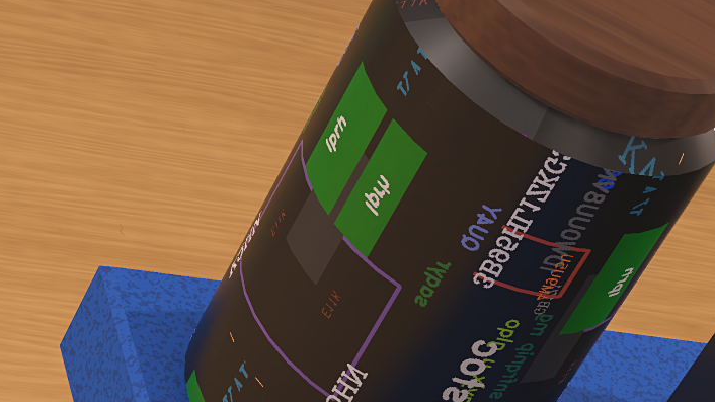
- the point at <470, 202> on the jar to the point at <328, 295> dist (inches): 1.6
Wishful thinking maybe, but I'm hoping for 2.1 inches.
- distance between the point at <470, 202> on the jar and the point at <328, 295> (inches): 1.6
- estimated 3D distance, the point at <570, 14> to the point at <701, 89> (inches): 1.1
